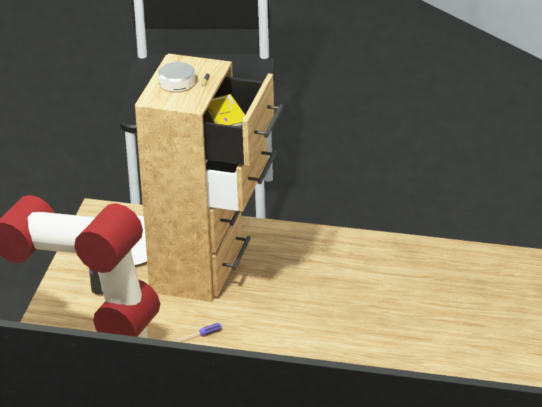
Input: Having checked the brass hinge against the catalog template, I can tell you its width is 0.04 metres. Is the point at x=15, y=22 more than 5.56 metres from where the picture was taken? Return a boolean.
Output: True
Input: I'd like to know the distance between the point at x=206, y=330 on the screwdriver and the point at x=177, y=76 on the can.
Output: 0.6 metres.
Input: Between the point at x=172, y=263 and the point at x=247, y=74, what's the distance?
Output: 1.48 metres.
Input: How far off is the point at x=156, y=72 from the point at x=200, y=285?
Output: 0.53 metres.
